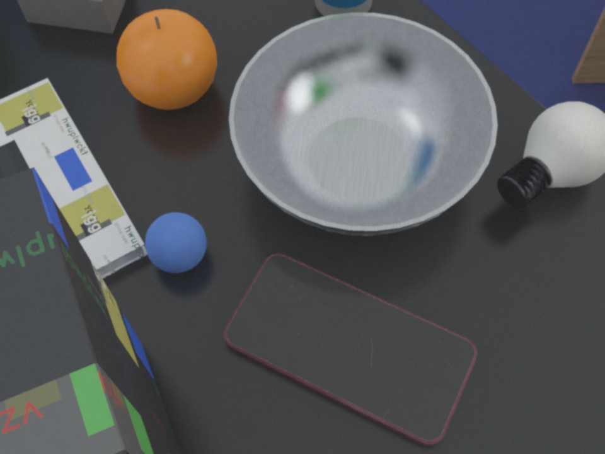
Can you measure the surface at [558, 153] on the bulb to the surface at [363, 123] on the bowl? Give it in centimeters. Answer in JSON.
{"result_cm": 14.2}
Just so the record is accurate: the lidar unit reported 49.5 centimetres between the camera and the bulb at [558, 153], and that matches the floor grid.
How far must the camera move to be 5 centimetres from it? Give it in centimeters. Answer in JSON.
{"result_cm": 44.5}
